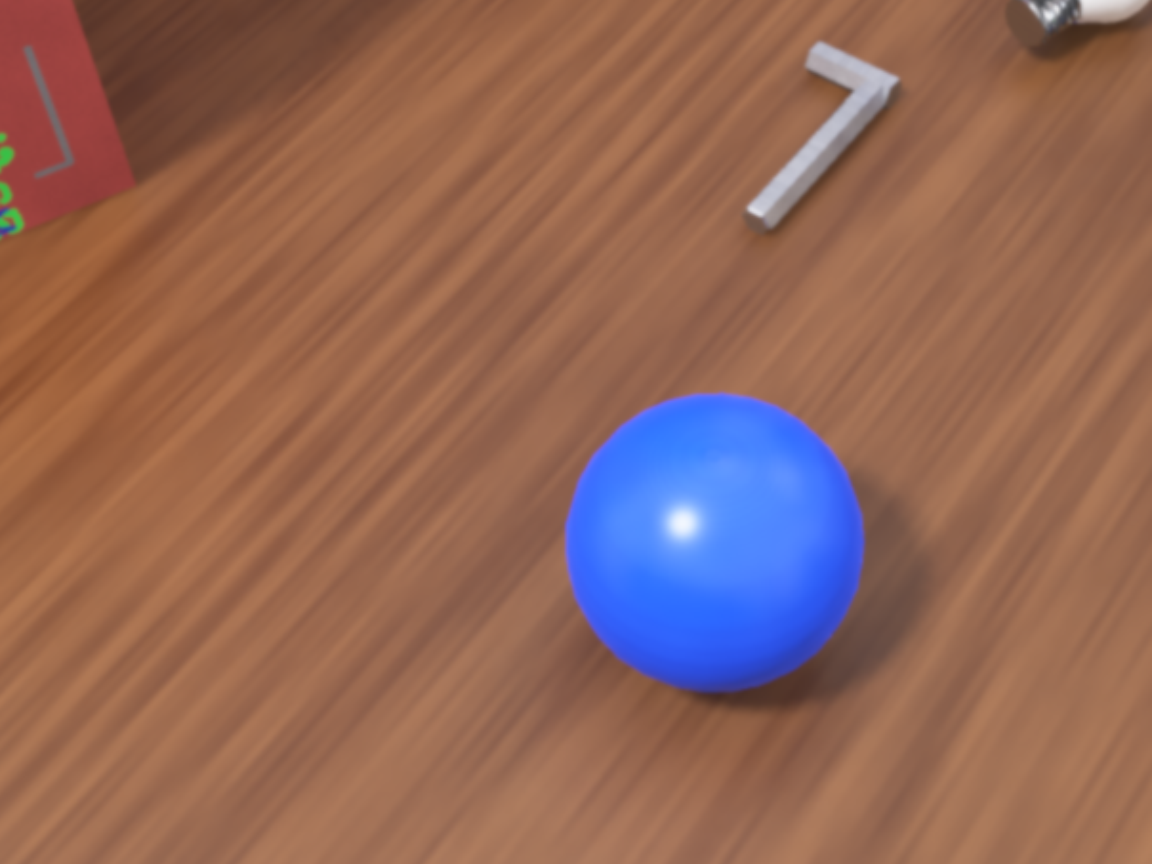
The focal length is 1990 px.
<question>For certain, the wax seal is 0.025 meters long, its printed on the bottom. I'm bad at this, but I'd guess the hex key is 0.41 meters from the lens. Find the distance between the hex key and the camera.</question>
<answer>about 0.476 meters</answer>
